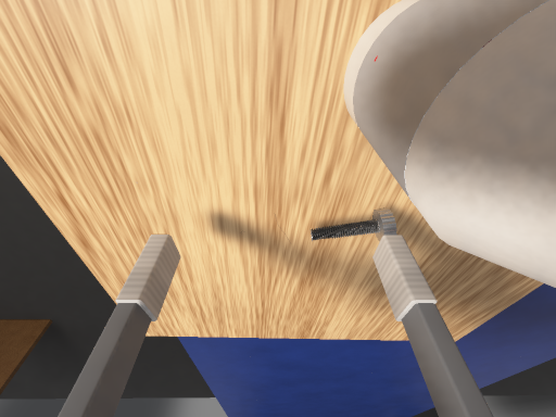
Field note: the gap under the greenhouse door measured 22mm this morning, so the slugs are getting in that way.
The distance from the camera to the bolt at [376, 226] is 128mm.
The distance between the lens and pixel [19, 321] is 1718mm.
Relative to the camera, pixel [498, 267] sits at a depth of 176mm.
